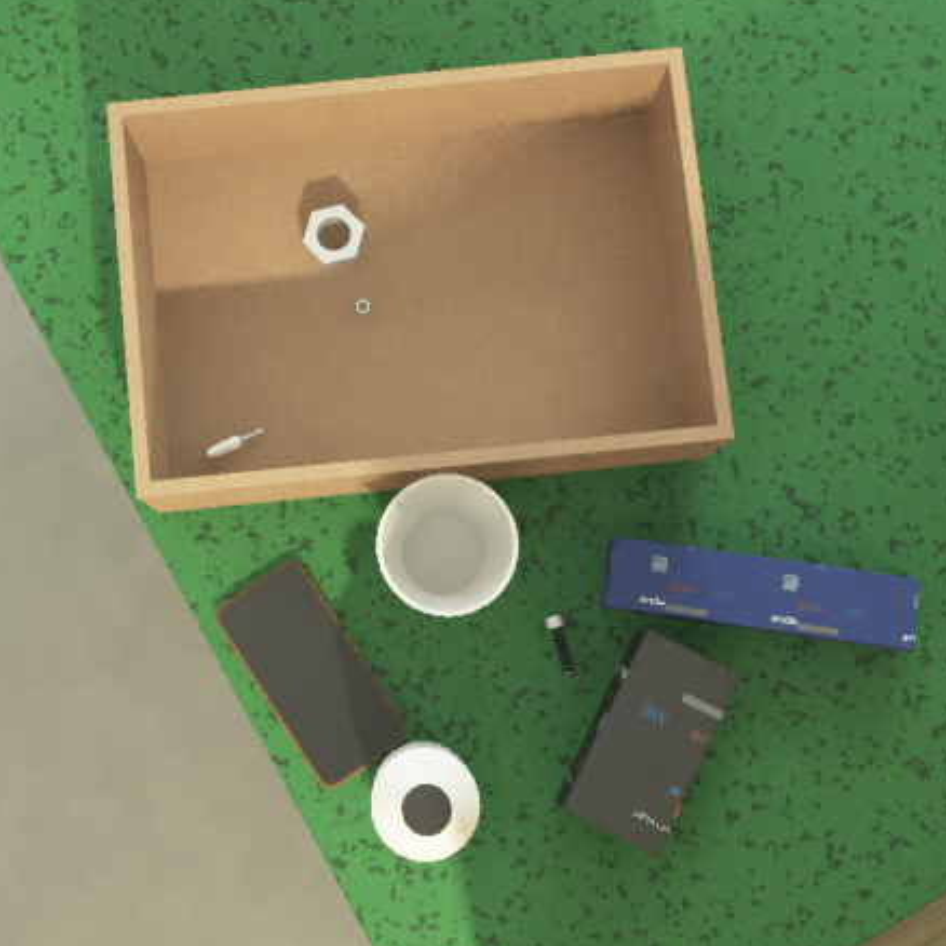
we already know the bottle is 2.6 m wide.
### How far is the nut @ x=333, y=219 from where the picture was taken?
51 inches

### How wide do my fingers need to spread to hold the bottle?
About 2.6 inches, going by the photo. Is 2.6 m a typo?

